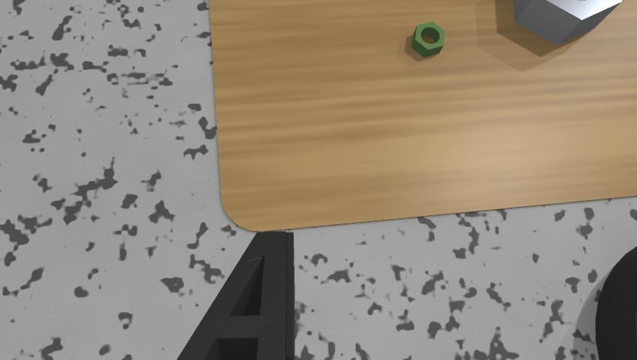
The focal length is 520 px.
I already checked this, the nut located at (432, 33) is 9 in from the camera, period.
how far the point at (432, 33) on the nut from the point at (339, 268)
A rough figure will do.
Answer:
4 in
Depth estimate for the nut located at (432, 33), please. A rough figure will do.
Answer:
9 in
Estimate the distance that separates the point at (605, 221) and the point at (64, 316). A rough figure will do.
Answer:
8 in
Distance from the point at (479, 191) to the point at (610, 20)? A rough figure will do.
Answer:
4 in
